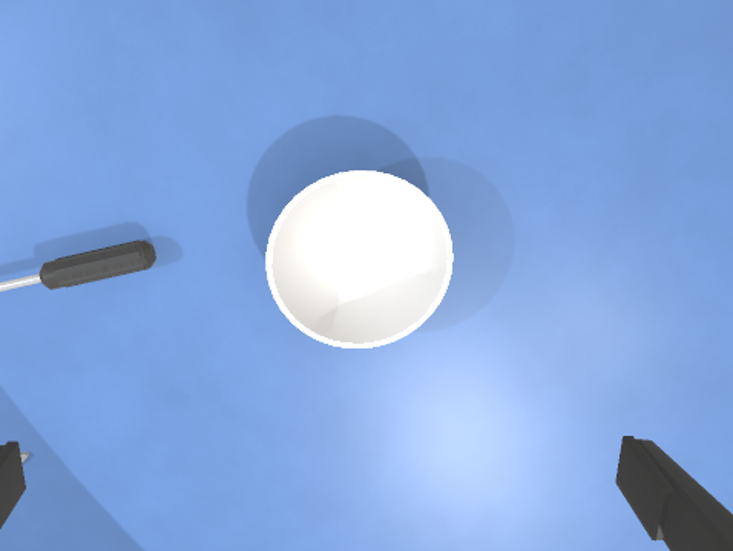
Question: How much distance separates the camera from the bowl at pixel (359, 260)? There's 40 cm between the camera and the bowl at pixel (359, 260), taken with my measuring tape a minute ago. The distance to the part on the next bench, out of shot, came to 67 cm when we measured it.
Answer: 40 cm

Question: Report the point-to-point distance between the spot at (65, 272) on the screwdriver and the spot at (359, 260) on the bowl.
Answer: 16.5 cm

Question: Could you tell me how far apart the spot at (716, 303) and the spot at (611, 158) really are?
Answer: 12 cm

